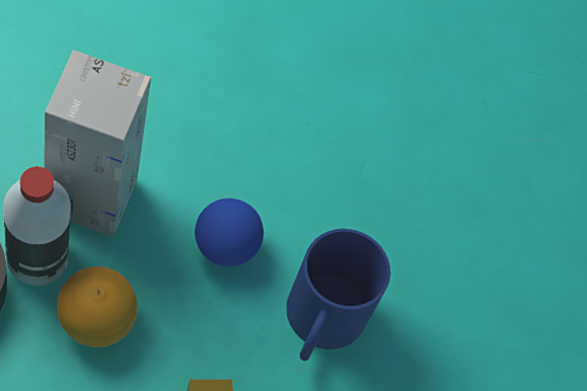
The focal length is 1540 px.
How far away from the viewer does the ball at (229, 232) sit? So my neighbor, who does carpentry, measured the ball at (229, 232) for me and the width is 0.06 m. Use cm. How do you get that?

True span = 6.0 cm (your figure)
Endpoints: (195, 231), (263, 231)
Apparent span = 263 − 195 = 68 px
Distance from the camera = focal length × true span / apparent span = 1540 × 6.0 / 68 = 135.9 cm
